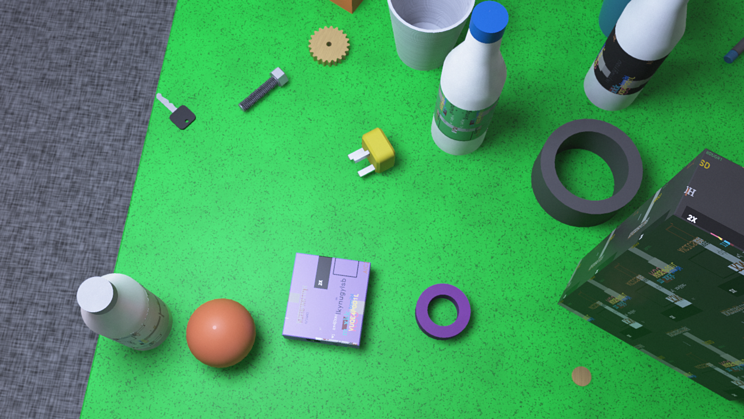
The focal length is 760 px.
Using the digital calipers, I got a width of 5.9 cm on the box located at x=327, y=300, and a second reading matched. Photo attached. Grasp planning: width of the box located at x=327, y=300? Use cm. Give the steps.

True span ≈ 5.9 cm (as stated)
So the width is 5.9 cm.
